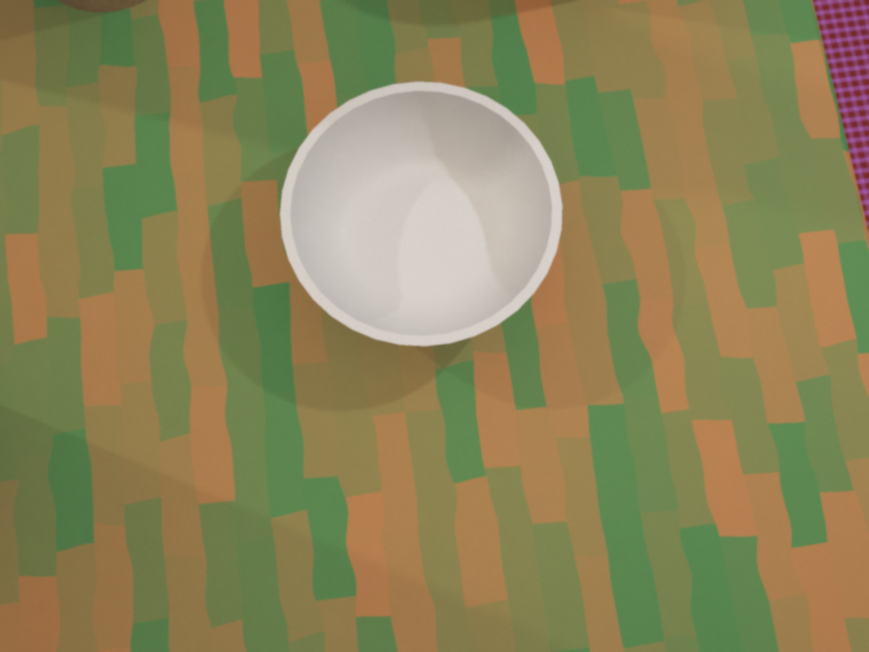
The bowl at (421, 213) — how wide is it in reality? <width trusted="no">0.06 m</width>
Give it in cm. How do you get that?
Distance from the camera: about 35.8 cm
Opposite edges: (282, 229), (560, 198)
Size in pixels = sqrt((560 - 282)^2 + (229 - 198)^2) = 280 px
Focal length: about 1210 px
Real size = distance from the camera * size in pixels / focal length = 35.8 * 280 / 1210 = 8.3 cm
